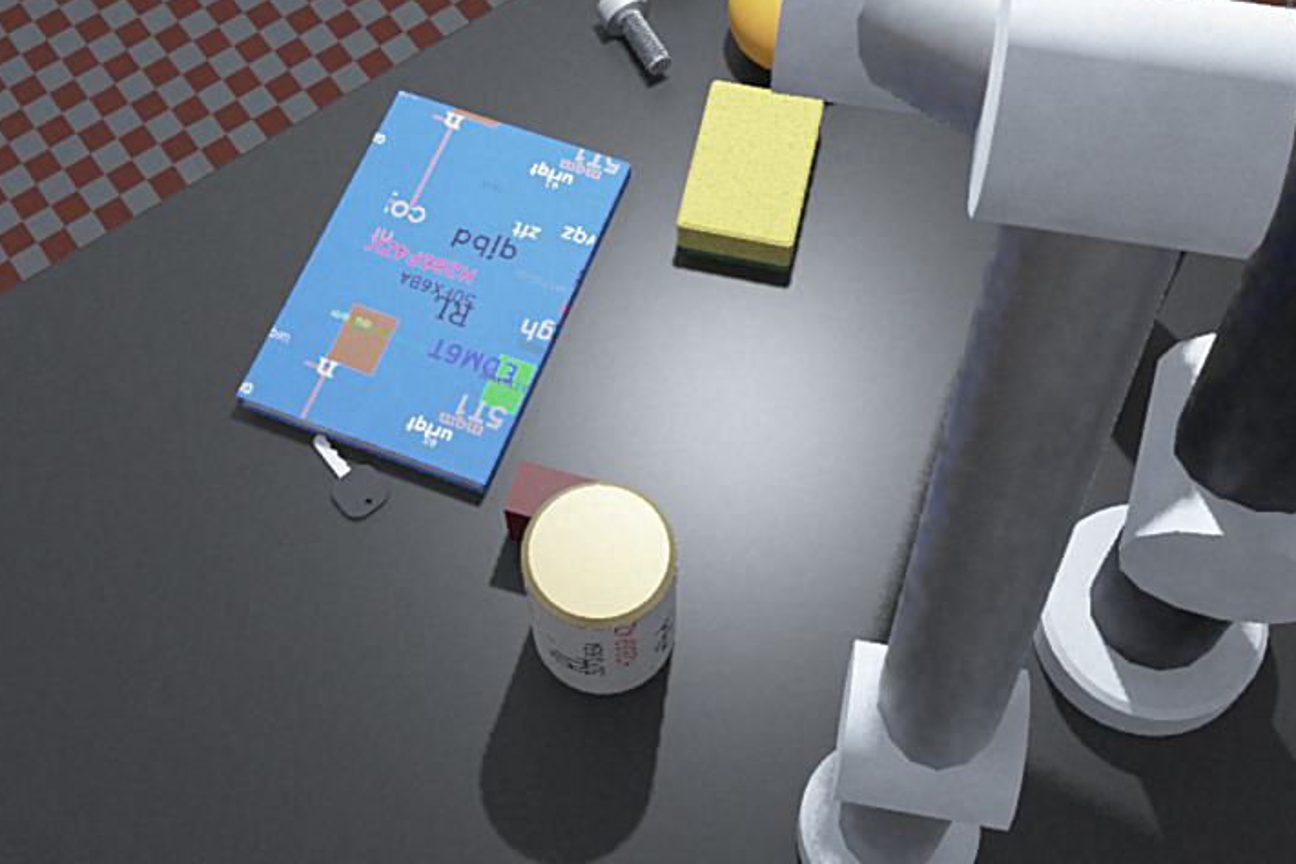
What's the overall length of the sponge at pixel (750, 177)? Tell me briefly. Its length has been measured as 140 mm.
The span of the sponge at pixel (750, 177) along its longest direction is 140 mm.
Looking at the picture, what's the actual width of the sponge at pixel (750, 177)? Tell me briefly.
Edge to edge, the sponge at pixel (750, 177) spans 86 mm.
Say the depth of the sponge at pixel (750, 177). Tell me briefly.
The sponge at pixel (750, 177) is at a depth of 1435 mm.
